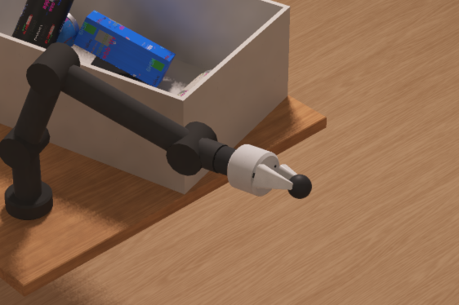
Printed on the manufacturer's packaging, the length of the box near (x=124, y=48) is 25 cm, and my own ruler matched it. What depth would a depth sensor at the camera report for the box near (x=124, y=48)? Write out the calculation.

Actual size = 25.0 cm (from the question)
Edges: (81, 25), (166, 71)
Size in the image = √((166 − 81)² + (71 − 25)²) = 97 px
Focal length ≈ 1610 px
Depth = focal length × actual size ÷ size in the image = 1610 × 25.0 ÷ 97 = 414.9 cm
